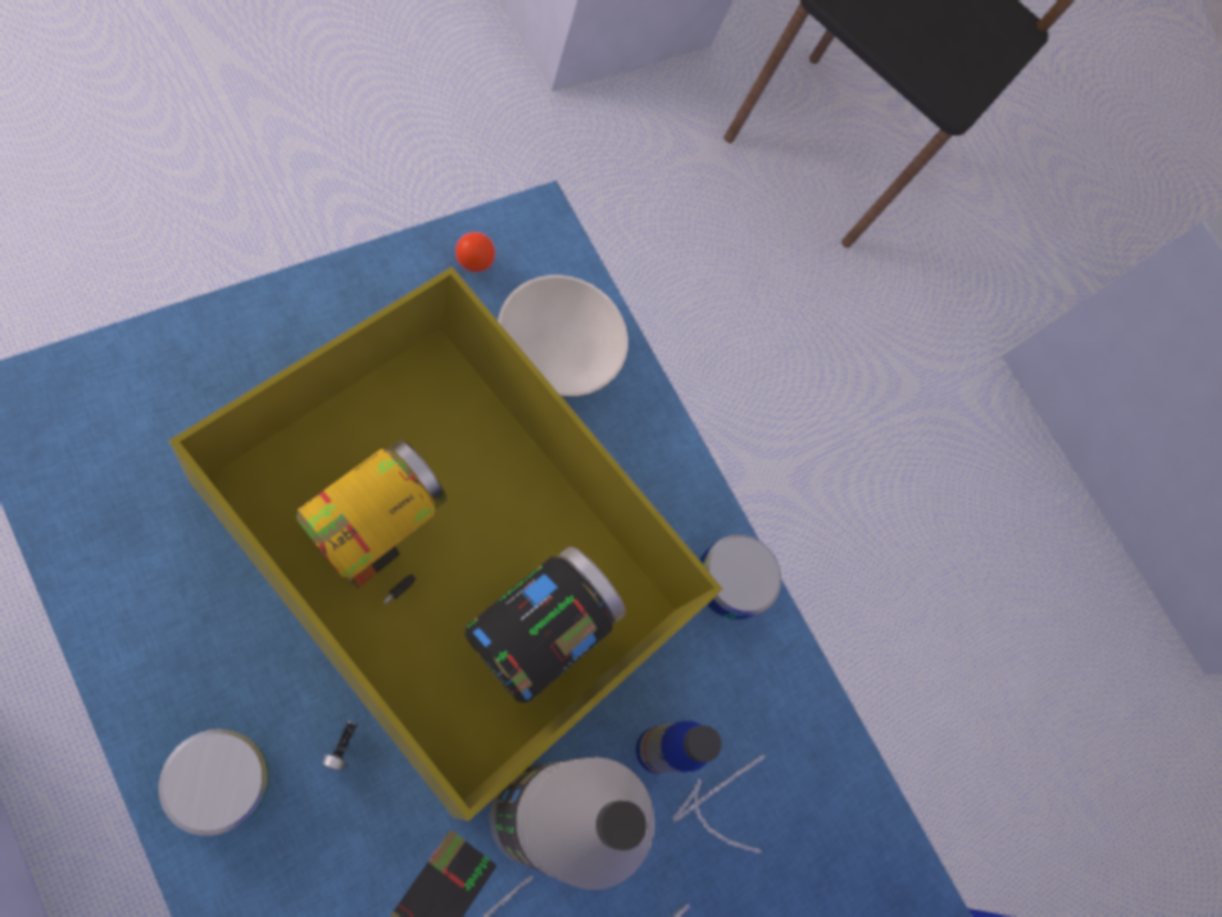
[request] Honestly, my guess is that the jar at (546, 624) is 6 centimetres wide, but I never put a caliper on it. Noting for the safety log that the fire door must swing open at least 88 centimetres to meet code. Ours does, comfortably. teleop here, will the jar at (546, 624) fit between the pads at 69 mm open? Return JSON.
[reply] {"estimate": false}
